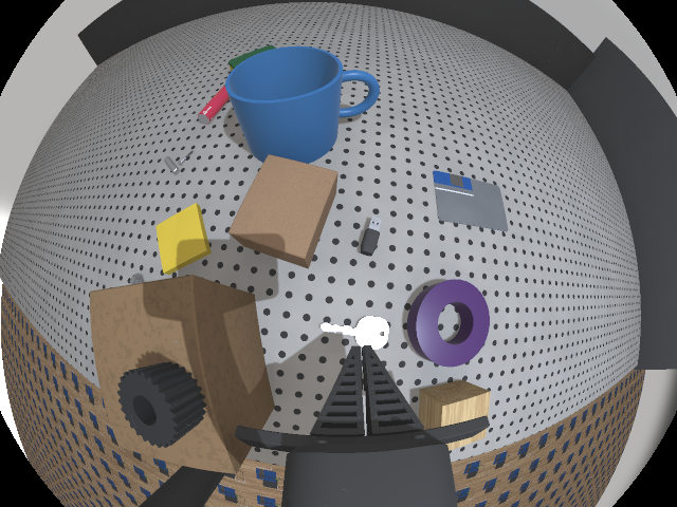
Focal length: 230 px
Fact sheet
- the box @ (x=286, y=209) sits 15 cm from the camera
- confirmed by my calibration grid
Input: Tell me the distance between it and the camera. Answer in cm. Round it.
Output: The depth is 15 cm.
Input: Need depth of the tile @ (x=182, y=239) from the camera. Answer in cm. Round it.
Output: The camera is 17 cm from the tile @ (x=182, y=239).
